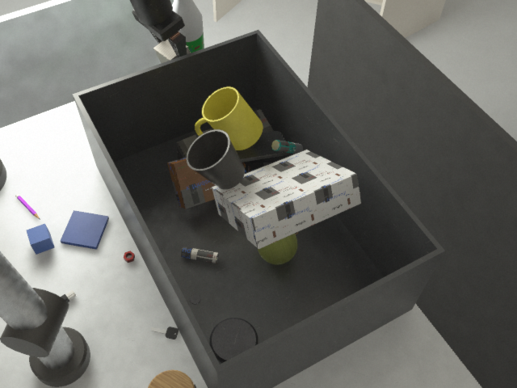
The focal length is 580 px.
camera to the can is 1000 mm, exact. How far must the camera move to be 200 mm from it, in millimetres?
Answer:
Going by the figure you gave, it's 800 mm.
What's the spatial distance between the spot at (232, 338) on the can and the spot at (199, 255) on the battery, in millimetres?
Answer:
It comes to 184 mm.
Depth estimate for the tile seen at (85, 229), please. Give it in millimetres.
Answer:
It's 1152 mm away.
